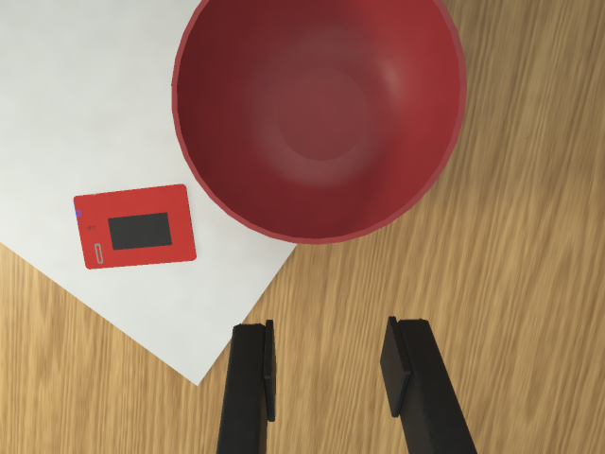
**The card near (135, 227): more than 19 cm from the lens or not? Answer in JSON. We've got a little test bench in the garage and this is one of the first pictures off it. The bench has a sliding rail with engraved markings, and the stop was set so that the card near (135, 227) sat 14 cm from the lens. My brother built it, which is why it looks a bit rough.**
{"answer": false}

